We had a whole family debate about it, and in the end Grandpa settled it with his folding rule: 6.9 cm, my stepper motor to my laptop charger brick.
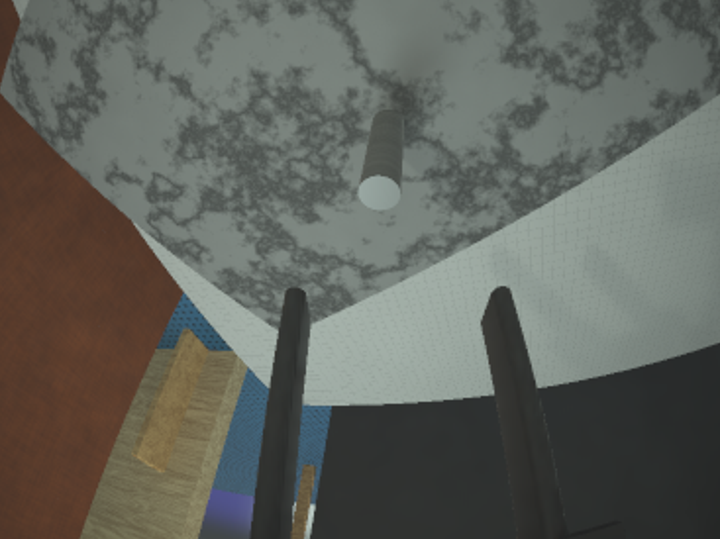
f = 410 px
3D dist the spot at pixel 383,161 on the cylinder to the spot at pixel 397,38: 7 cm.
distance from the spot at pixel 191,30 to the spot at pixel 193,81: 3 cm.
